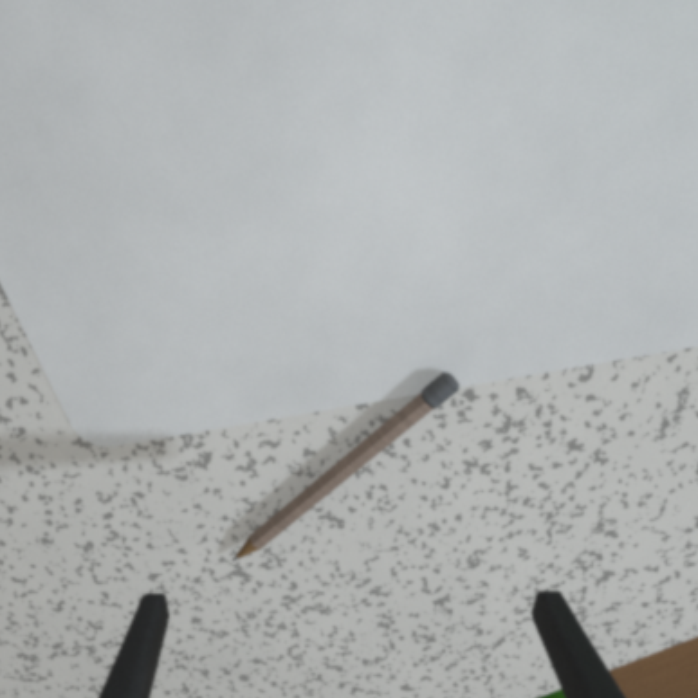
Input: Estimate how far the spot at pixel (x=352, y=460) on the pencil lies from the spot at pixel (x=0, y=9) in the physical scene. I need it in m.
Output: ~0.149 metres
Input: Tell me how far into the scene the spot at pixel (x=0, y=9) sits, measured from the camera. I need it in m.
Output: ~0.125 metres
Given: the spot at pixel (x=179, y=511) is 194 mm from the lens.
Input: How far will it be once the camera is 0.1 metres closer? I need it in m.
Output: 0.094 metres
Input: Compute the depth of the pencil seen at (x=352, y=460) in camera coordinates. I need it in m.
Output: ~0.18 metres
